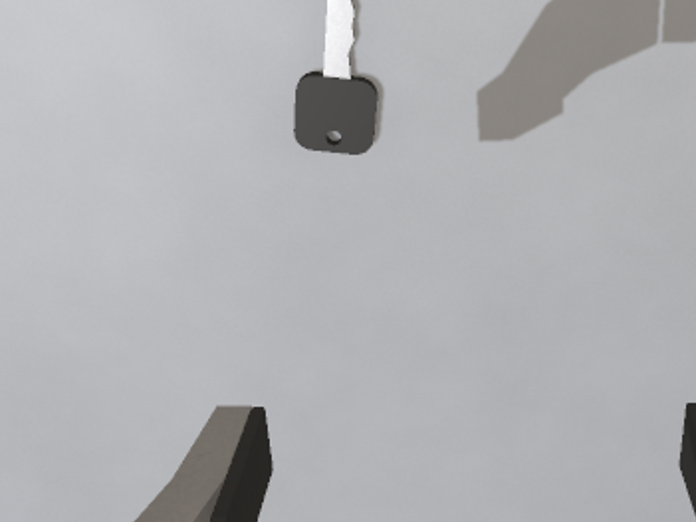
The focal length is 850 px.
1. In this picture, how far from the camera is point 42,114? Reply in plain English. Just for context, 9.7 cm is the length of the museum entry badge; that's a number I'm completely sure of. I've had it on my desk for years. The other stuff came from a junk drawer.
Depth: 22.6 cm.
